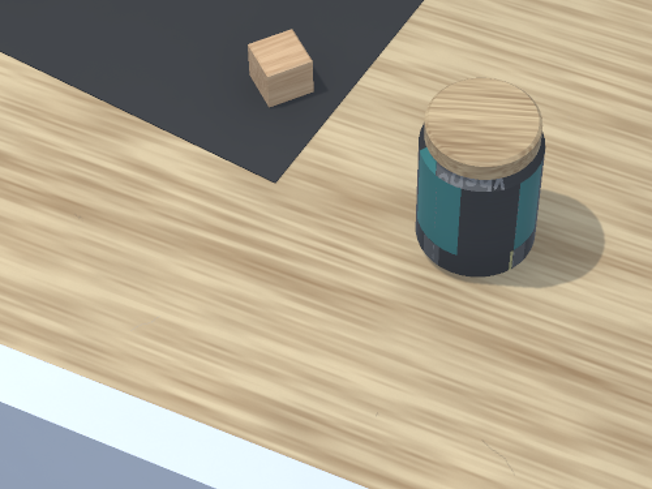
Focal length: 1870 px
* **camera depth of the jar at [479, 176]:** 1011 mm.
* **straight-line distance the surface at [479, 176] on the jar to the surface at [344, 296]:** 119 mm.
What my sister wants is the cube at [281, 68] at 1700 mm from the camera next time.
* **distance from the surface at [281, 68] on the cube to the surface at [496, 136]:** 183 mm.
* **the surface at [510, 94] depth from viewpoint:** 1033 mm.
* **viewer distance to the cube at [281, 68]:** 1144 mm.
